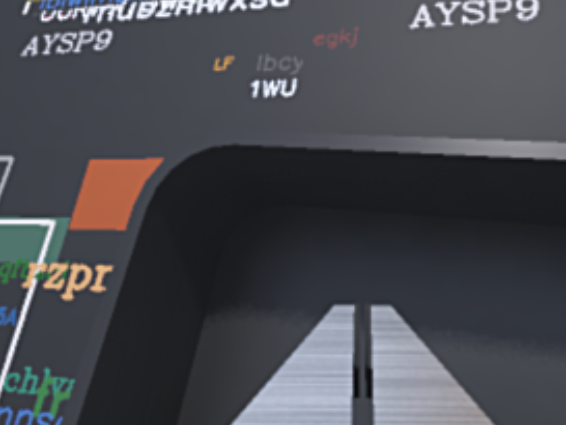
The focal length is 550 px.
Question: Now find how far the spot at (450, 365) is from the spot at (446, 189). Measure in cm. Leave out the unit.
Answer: 8.5

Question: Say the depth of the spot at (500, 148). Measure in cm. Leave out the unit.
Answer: 20.7

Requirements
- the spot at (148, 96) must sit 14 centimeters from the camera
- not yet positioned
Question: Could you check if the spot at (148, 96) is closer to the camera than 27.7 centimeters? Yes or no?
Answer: No.

